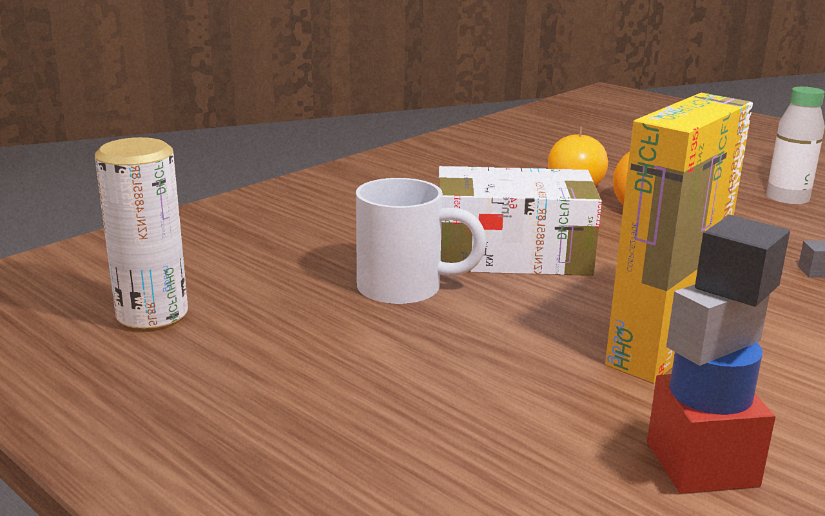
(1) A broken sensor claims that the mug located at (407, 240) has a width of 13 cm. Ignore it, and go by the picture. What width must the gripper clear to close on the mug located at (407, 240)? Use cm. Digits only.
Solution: 10.1
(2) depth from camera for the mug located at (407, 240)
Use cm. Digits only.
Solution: 70.4
